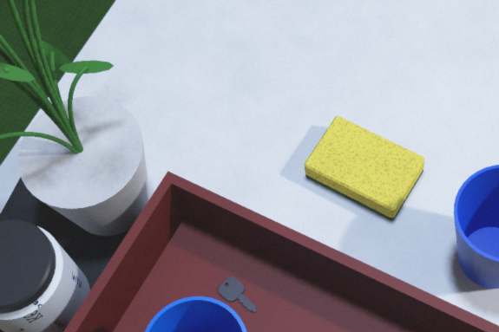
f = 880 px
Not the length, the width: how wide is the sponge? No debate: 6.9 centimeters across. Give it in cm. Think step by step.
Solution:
Actual span: about 6.9 cm (your figure)
Answer: 6.9 cm
